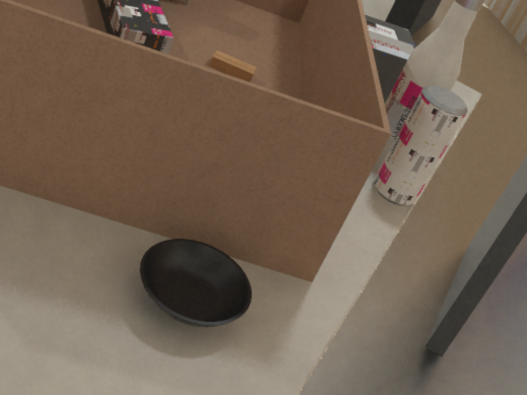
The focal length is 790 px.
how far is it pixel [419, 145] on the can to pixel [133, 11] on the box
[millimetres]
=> Just about 380 mm.
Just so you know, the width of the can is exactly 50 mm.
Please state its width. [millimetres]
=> No need to estimate: it's 50 mm.
